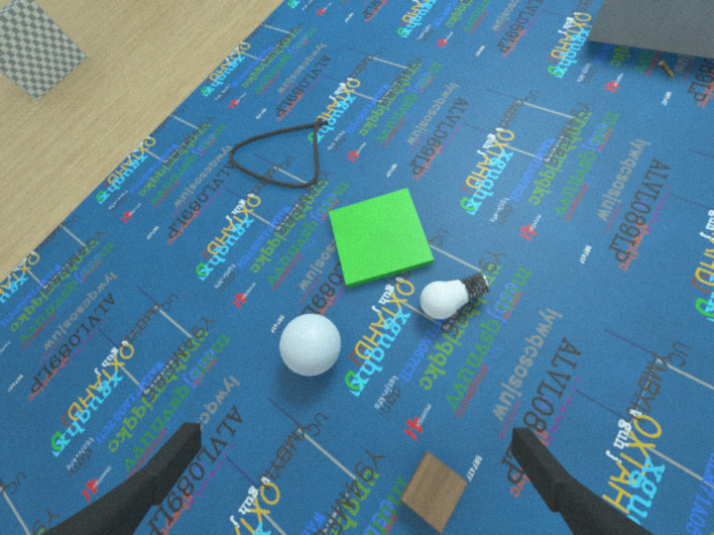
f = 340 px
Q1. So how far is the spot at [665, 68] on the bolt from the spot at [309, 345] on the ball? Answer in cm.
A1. 38.7 centimeters

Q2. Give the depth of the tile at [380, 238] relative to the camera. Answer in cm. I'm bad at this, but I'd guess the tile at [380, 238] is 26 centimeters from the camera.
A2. 27.8 centimeters

